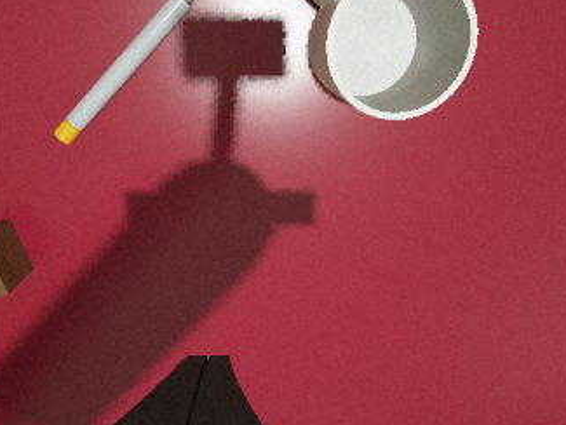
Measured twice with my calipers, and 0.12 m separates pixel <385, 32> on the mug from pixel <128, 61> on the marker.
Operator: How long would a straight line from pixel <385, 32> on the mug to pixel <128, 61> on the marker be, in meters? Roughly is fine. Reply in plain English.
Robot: Straight line: 0.12 m.
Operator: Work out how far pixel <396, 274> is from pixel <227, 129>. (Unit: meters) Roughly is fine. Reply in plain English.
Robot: Straight line: 0.12 m.
